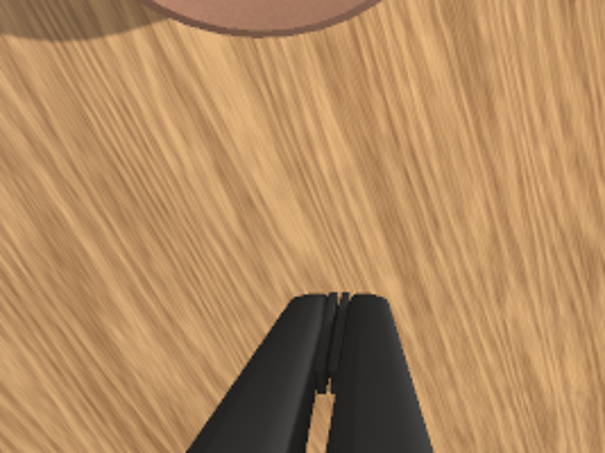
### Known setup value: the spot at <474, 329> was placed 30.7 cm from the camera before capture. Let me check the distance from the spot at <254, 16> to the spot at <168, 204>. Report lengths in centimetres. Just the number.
9.1

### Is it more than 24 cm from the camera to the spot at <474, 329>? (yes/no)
yes

